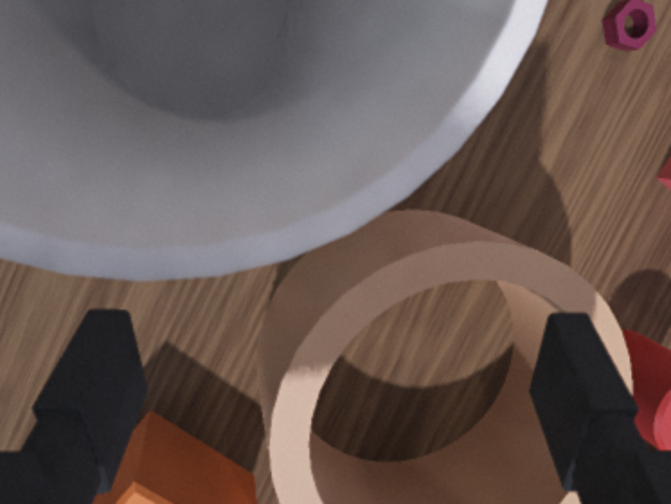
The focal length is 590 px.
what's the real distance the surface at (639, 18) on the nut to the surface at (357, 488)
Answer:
16.4 centimeters
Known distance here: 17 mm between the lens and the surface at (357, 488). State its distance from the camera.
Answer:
Roughly 17.4 centimeters. The 17 mm figure must have the wrong number or unit.
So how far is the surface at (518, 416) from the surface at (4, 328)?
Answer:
15.2 centimeters
